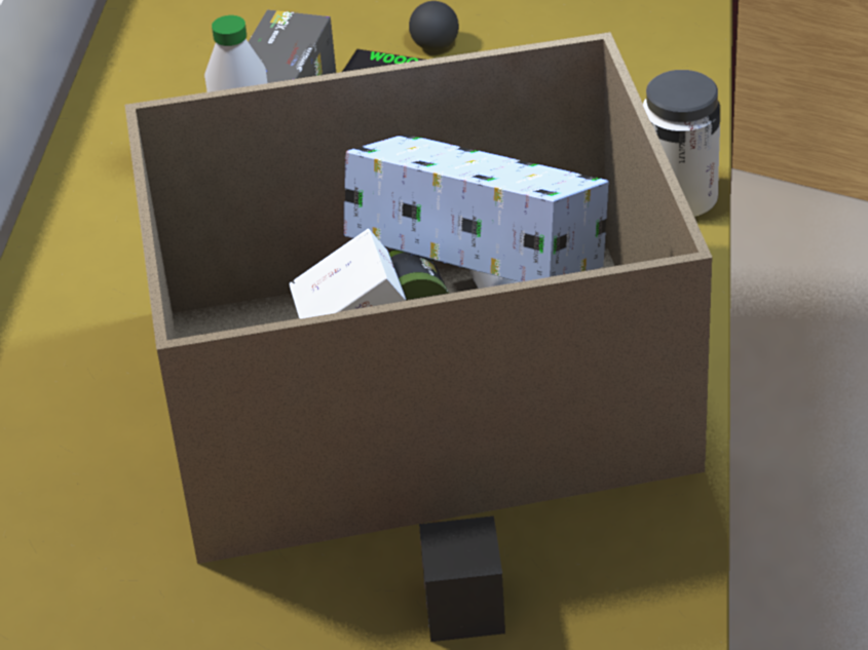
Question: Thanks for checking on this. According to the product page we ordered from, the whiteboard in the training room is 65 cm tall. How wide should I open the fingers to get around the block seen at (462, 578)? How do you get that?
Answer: Depth: about 152.2 cm
Opposite edges: (424, 583), (501, 574)
Size in the image = sqrt((501 - 424)^2 + (583 - 574)^2) = 78 px
Focal length: about 2140 px
Physical size = depth * size in the image / focal length = 152.2 * 78 / 2140 = 5.5 cm
